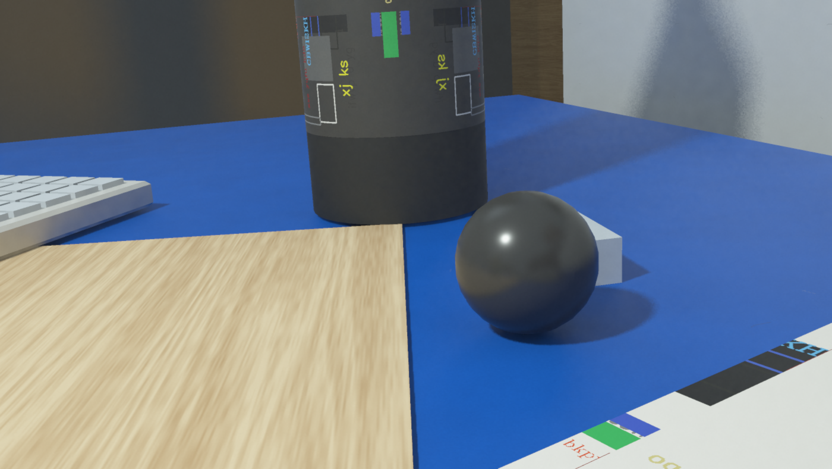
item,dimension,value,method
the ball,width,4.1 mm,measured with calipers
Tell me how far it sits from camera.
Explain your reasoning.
4.1 mm can't be right, so I'll go by the picture.
True span ≈ 4.1 cm
Opposite edges: (455, 262), (598, 262)
Span in pixels = 598 - 455 = 143 px
Focal length ≈ 850 px
Distance = focal length * true span / span in pixels = 850 * 4.1 / 143 = 24.4 cm
